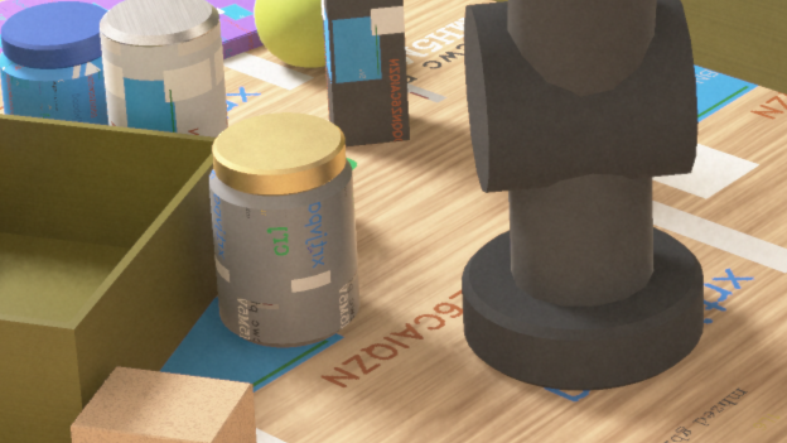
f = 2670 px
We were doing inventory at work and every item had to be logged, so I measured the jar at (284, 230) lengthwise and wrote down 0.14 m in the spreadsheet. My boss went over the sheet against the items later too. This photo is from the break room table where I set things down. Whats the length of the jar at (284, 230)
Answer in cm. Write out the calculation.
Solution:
True size ≈ 14.0 cm, as given
Answer: 14.0 cm
